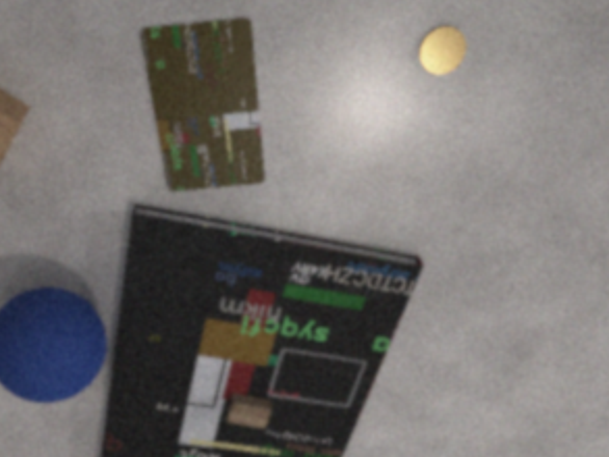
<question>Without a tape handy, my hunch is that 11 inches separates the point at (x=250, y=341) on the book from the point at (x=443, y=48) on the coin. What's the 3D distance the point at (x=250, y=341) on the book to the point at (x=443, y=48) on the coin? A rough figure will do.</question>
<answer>8 inches</answer>
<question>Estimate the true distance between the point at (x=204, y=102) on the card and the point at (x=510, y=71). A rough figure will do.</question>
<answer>6 inches</answer>
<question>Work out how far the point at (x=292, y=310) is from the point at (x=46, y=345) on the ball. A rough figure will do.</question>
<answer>6 inches</answer>
